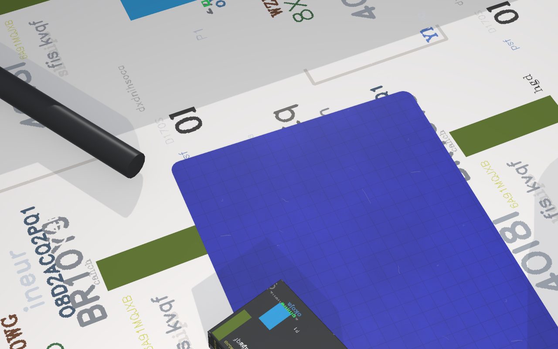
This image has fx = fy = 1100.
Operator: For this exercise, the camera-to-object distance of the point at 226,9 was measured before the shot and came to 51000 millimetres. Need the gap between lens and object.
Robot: Roughly 1086 millimetres. The 51000 millimetres figure must have the wrong number or unit.
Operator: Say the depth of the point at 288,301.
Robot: 862 millimetres
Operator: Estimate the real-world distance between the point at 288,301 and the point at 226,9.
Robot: 350 millimetres
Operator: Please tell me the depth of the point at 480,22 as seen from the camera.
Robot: 1080 millimetres
